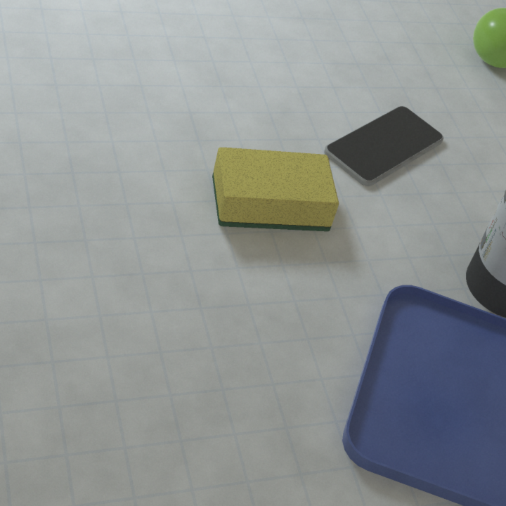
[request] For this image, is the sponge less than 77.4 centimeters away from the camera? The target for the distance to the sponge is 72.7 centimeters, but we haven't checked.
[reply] No.
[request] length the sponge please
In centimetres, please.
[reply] About 11.9 centimeters.
